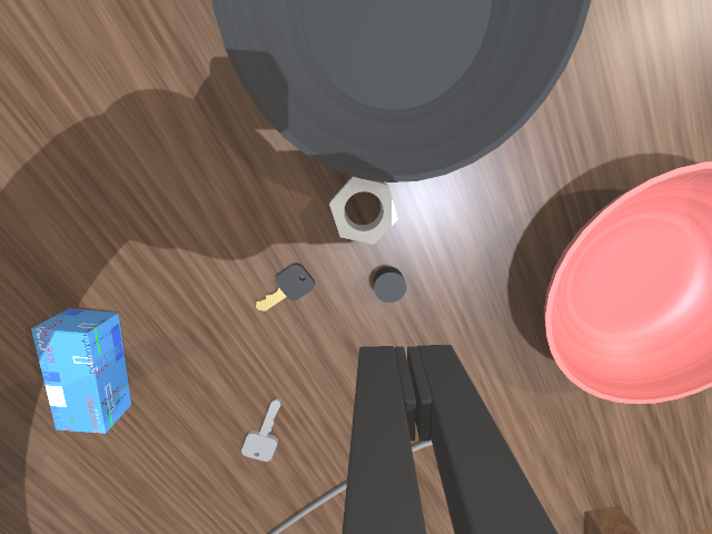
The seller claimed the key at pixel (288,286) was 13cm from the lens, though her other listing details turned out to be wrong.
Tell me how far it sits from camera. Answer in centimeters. 19.5 centimeters
